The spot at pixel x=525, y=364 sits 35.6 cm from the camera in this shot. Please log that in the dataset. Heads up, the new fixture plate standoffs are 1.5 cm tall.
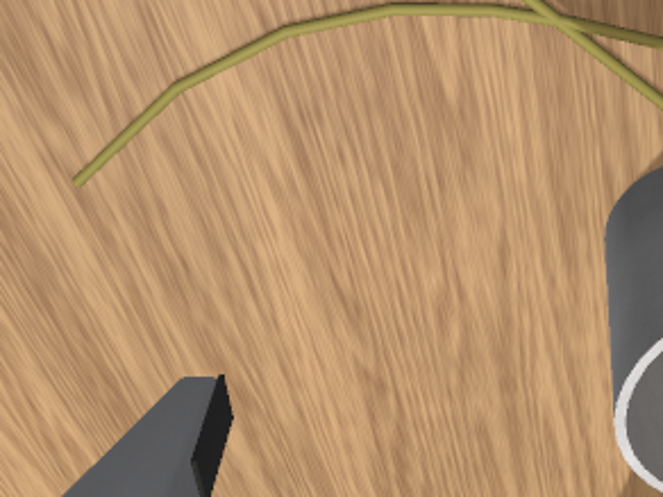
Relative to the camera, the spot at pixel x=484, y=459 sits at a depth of 40 cm.
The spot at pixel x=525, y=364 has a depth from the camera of 35.6 cm.
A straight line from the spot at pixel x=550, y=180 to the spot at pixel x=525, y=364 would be 10.2 cm long.
